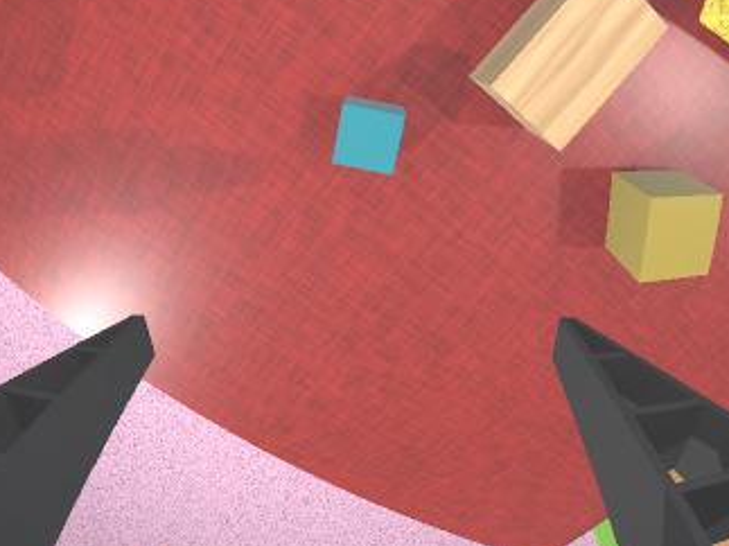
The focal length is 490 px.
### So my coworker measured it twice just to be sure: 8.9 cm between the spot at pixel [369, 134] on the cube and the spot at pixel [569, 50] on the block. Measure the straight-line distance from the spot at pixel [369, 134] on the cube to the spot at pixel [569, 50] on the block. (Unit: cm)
8.9

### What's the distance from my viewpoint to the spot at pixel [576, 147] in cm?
22.2

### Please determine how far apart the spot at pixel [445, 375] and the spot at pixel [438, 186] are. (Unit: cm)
11.9

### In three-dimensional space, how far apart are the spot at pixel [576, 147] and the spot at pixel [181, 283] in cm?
22.7

